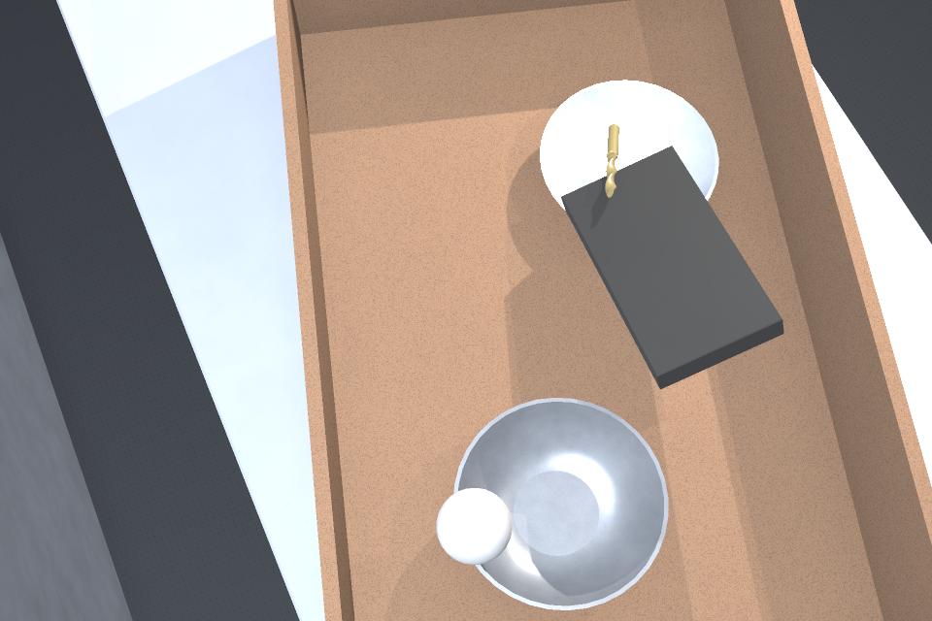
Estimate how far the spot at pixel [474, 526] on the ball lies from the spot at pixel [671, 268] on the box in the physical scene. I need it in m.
0.241

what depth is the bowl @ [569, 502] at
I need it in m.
0.874

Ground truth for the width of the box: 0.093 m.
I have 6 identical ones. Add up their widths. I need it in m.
0.558

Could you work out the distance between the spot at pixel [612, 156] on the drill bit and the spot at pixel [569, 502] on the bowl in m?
0.262

